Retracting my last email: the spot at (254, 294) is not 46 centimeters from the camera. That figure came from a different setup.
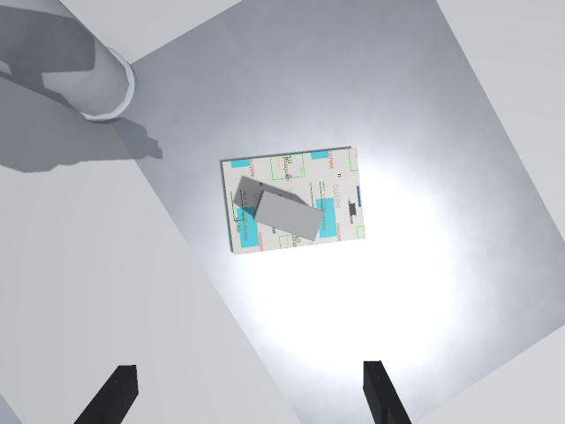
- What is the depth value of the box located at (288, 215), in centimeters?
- around 38.2 centimeters
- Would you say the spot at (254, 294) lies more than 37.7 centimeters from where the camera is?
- yes
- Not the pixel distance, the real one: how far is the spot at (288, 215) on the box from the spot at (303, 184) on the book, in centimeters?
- around 8.6 centimeters
